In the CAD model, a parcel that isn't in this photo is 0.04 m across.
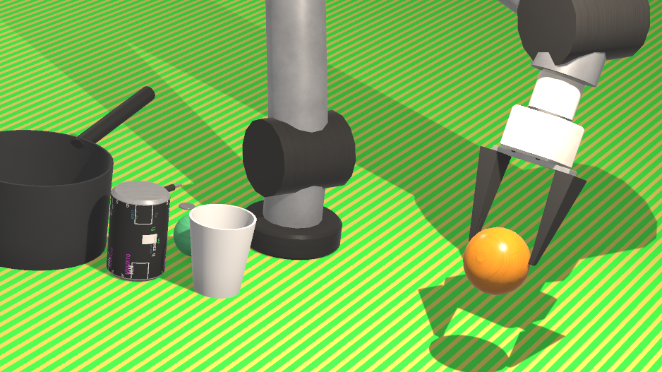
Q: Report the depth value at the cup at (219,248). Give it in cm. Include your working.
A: Physical size ≈ 7.1 cm
Opposite edges: (191, 251), (248, 251)
Apparent size = 248 − 191 = 57 px
Focal length ≈ 1980 px
Depth = focal length × physical size / apparent size = 1980 × 7.1 / 57 = 246.6 cm
